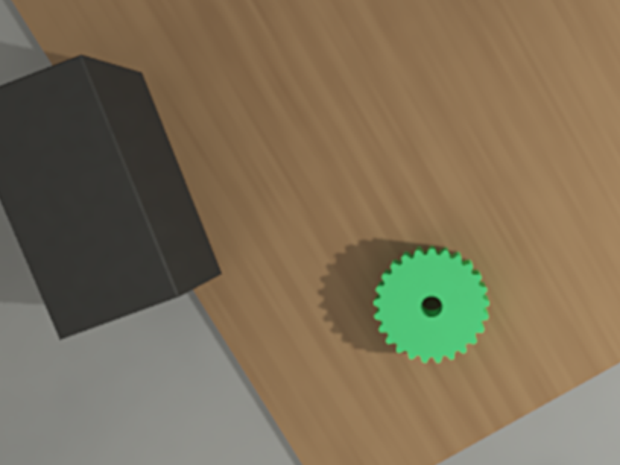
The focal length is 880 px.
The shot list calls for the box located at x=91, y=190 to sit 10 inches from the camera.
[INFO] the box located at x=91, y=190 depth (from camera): 12 inches
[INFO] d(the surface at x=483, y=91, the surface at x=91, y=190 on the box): 6 inches
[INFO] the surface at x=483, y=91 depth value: 14 inches
